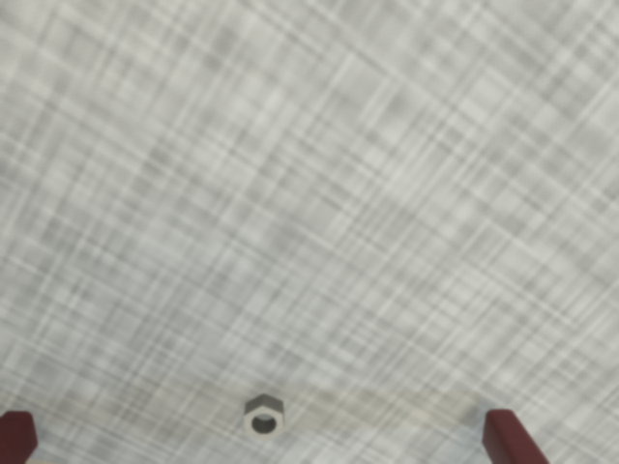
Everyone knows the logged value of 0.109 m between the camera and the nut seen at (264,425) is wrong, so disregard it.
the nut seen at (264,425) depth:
0.124 m
